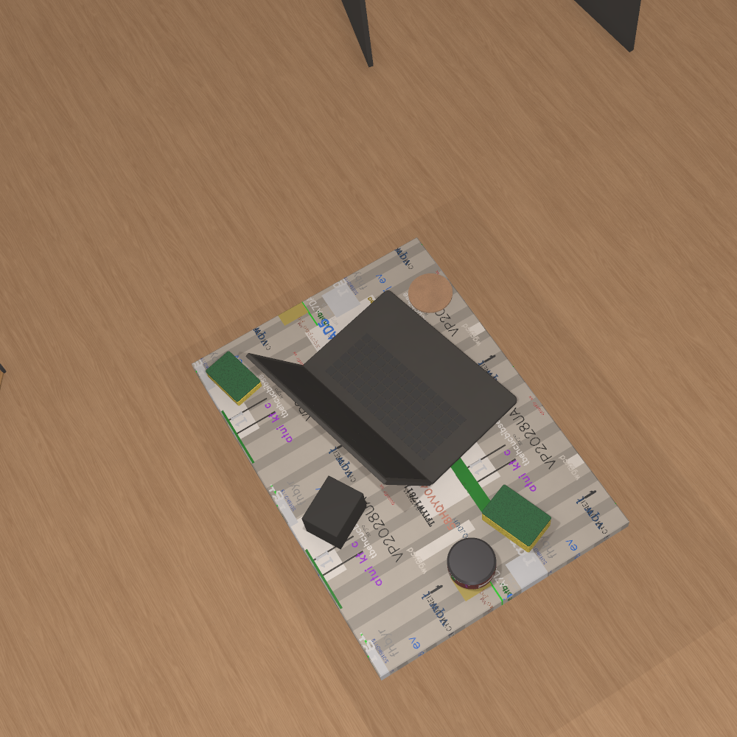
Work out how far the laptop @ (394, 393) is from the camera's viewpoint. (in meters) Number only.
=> 2.33
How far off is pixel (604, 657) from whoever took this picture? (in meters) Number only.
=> 2.7
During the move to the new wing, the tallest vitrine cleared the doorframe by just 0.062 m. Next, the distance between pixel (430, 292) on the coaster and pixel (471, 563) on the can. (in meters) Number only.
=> 0.56
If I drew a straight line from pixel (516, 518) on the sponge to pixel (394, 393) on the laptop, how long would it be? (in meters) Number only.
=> 0.34
